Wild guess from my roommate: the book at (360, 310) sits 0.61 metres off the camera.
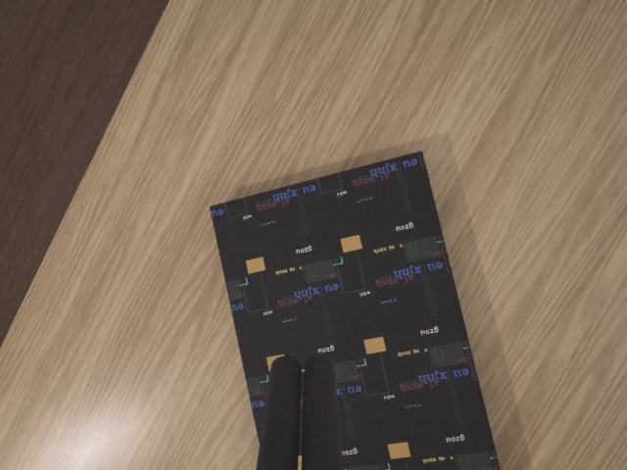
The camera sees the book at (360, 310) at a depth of 0.242 metres.
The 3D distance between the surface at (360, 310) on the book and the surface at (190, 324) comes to 0.134 metres.
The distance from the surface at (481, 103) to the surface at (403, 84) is 0.055 metres.
